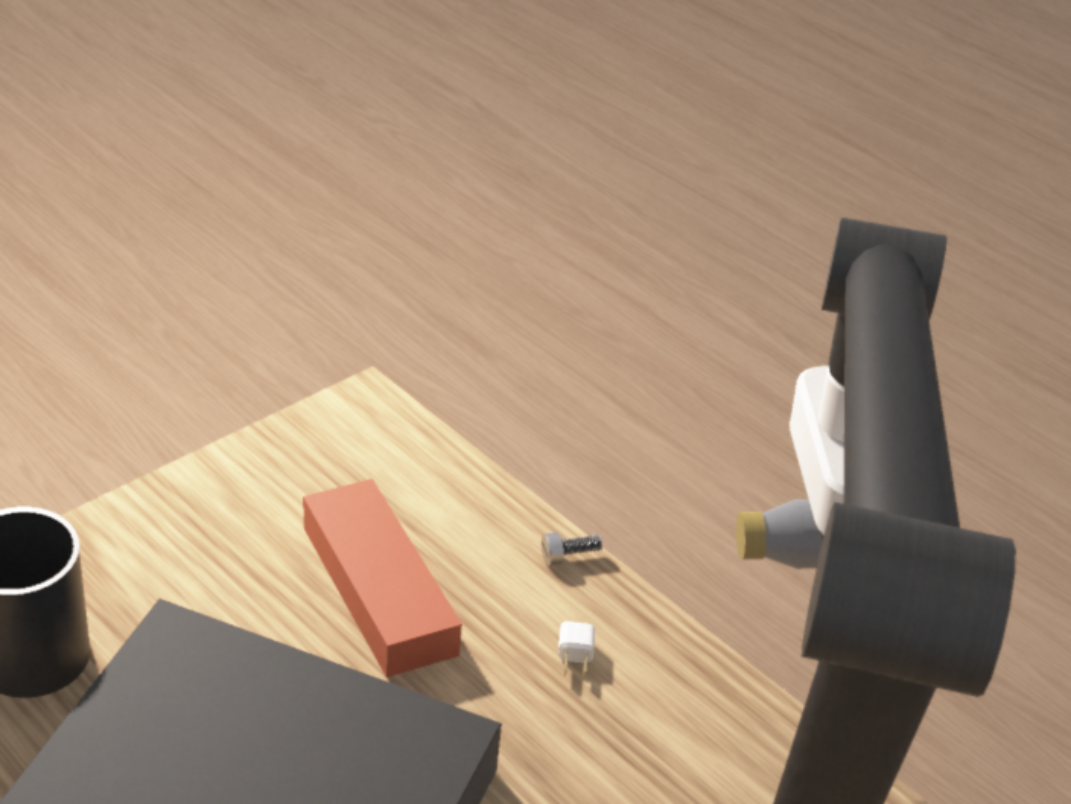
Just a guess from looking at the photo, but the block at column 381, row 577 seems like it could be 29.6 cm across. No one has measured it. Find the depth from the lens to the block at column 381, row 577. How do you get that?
Physical span ≈ 6.1 cm
Edge pixels: (343, 597), (419, 555)
Span in pixels = √((419 - 343)² + (597 - 555)²) = 87 px
Focal length ≈ 1780 px
Depth = focal length · physical span / span in pixels = 1780 · 6.1 / 87 = 124.8 cm
